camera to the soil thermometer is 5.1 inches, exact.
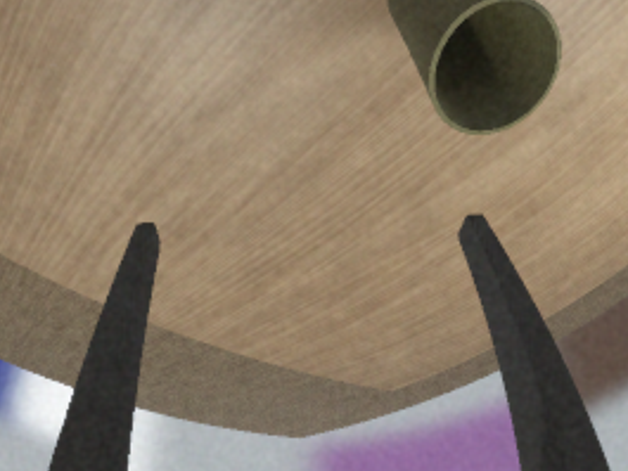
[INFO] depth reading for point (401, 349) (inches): 28.5
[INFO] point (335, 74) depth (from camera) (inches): 11.2
